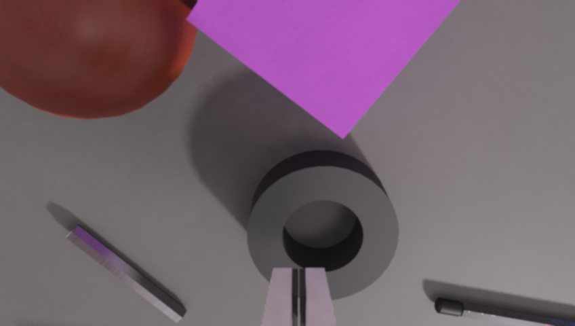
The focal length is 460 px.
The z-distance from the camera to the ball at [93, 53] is 11 centimeters.
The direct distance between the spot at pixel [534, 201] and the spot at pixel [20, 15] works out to 20 centimeters.
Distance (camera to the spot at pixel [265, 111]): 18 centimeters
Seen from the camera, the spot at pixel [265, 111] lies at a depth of 18 centimeters.
